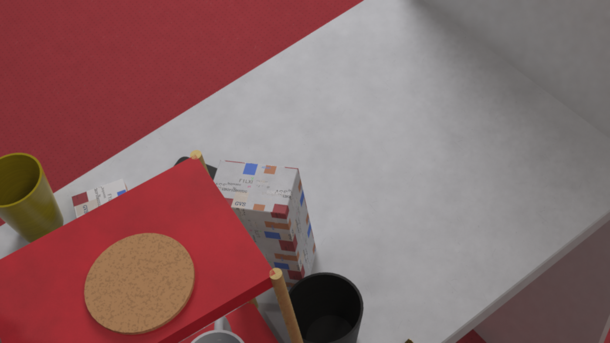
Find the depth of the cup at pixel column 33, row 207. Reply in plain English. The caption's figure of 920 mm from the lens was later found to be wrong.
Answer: I'd say 1059 mm.
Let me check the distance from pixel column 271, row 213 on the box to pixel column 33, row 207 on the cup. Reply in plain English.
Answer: I get 354 mm.
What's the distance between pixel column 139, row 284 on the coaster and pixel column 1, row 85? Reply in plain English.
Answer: 2192 mm or so.
